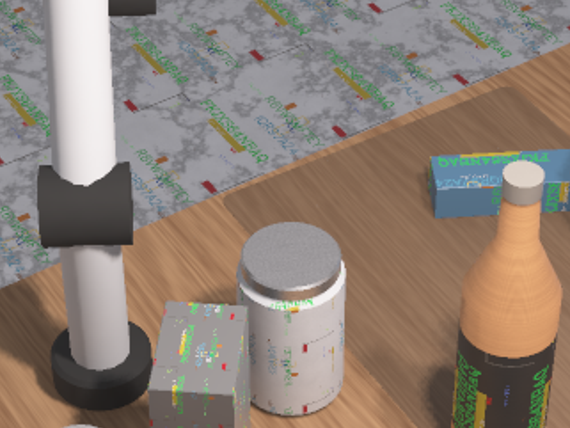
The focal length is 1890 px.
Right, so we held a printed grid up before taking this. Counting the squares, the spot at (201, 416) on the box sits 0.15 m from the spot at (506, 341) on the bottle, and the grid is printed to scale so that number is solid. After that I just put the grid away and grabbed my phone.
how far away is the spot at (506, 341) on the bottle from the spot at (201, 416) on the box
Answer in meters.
0.15 m.
